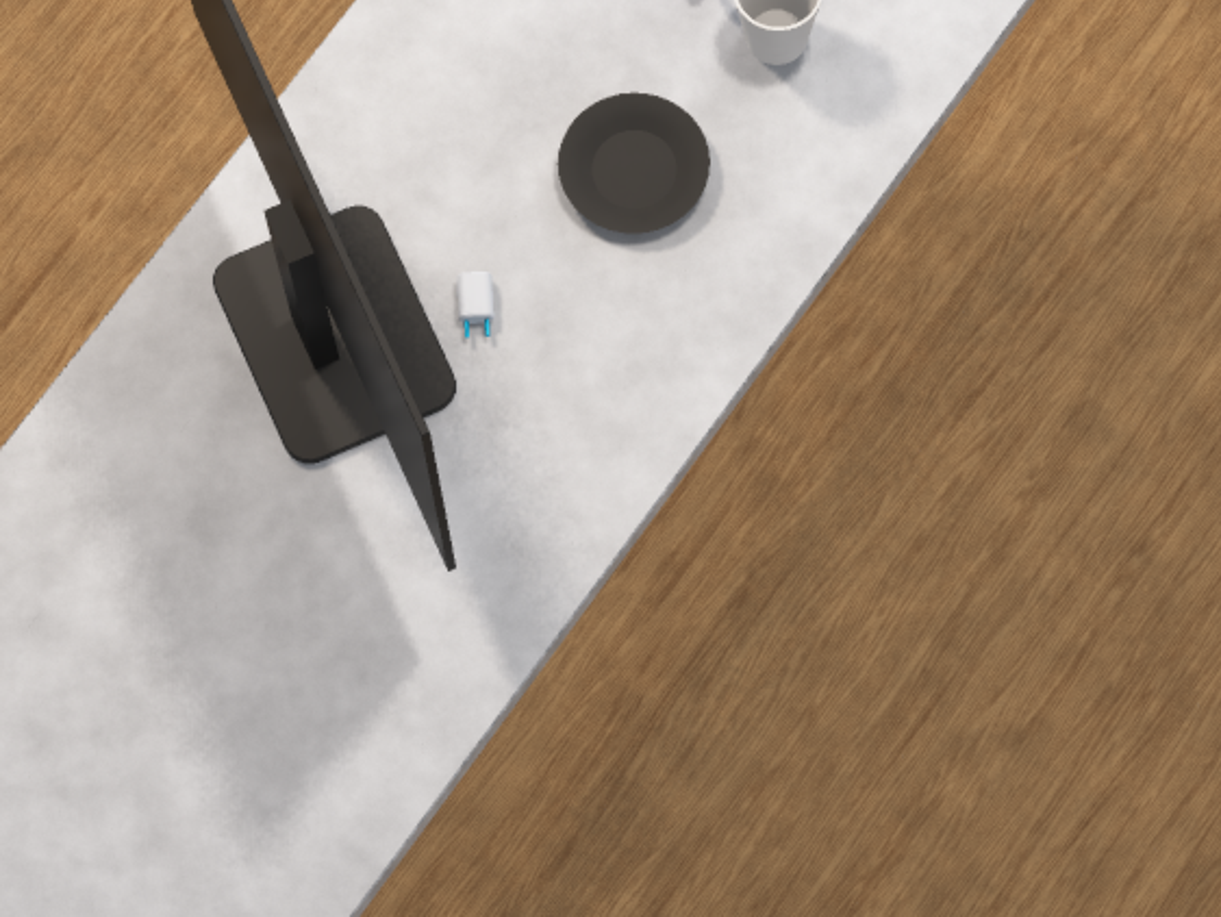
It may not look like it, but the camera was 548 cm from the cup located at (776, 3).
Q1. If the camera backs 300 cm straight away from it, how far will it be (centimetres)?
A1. 848 cm

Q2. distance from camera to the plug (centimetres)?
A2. 534 cm

